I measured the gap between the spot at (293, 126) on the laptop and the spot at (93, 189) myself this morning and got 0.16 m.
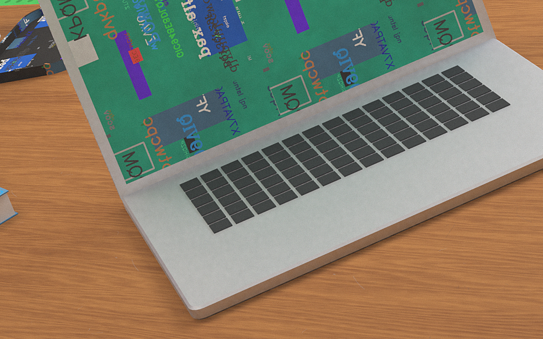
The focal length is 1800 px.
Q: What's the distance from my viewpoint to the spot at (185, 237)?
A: 1.2 m
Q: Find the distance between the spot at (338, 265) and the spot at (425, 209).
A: 0.07 m
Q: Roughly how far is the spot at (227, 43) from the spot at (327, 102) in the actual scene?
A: 0.09 m
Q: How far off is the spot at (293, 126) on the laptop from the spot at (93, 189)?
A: 0.16 m
